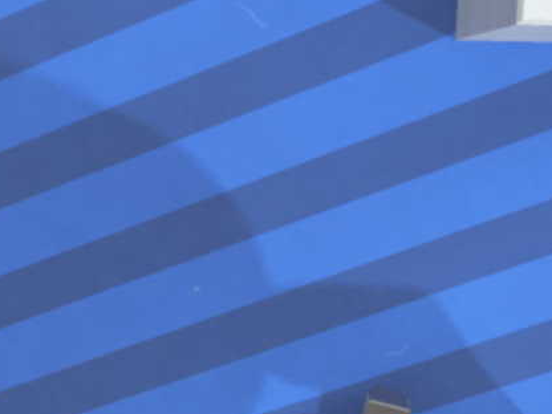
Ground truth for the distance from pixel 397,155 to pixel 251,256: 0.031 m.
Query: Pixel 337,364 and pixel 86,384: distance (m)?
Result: I get 0.047 m.
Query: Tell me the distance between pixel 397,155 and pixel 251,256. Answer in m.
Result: You said it's 0.031 m.
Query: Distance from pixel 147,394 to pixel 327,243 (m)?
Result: Straight line: 0.044 m.
